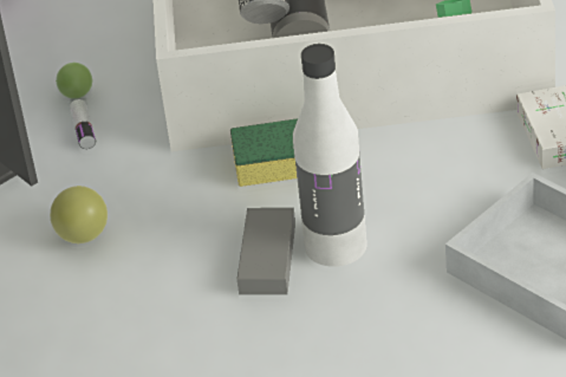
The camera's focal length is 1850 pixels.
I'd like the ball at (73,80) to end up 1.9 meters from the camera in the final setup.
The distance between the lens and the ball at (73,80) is 1.98 meters.
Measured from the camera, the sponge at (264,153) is 1.85 meters away.
